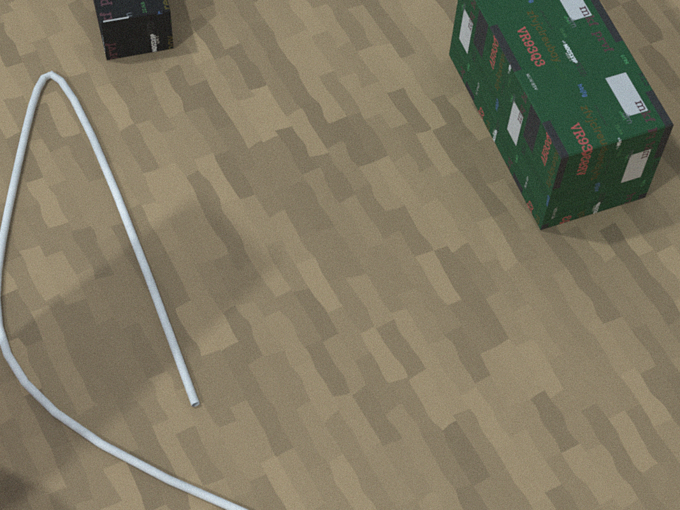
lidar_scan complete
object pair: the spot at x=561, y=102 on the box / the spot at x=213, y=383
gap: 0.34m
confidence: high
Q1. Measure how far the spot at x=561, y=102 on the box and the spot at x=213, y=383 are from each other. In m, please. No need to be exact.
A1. 0.34m

